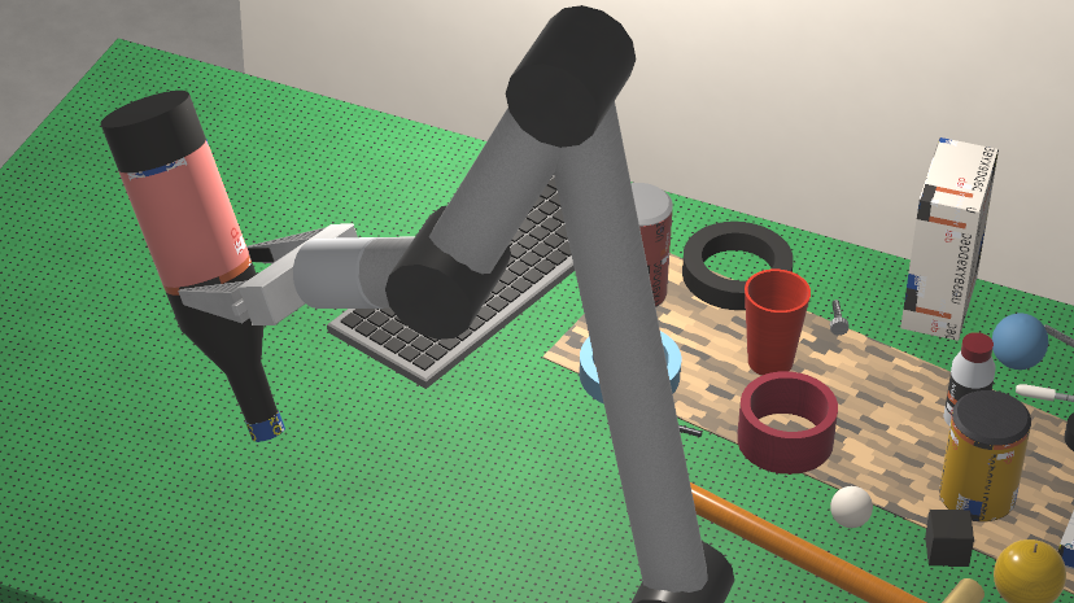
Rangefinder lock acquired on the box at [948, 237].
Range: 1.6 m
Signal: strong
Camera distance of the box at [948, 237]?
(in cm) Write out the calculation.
Distance from the camera ≈ 160.0 cm (your figure)
No estimate is needed, so the answer is 160.0 cm.
